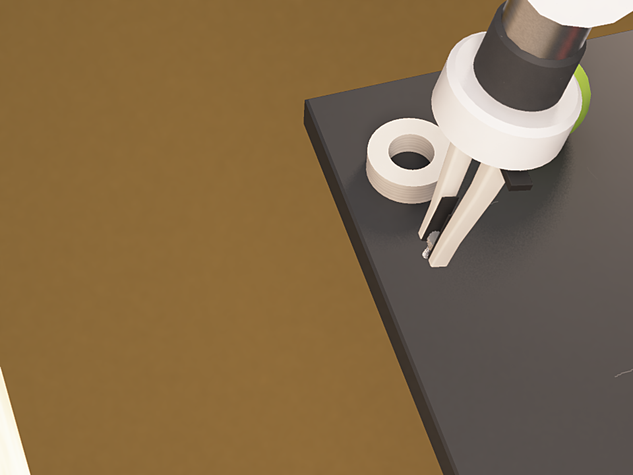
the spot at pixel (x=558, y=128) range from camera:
4 feet
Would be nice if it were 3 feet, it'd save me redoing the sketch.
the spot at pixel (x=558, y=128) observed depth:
4 feet
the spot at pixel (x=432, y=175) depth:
5 feet
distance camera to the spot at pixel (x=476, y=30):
9 feet
